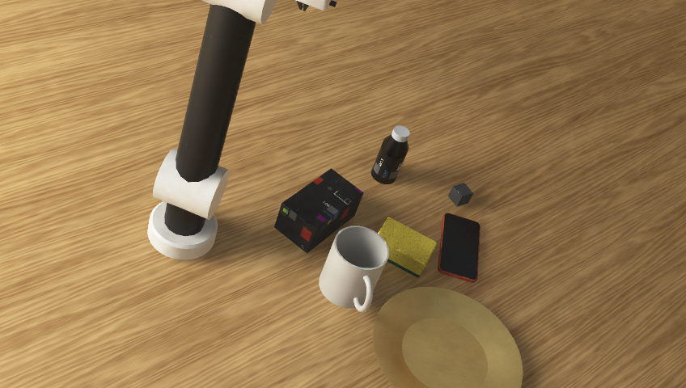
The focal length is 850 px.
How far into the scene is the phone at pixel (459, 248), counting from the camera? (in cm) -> 150
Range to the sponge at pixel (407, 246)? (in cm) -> 142.6
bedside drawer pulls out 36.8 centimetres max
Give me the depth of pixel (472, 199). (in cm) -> 161.3
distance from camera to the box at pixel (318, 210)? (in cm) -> 139.7
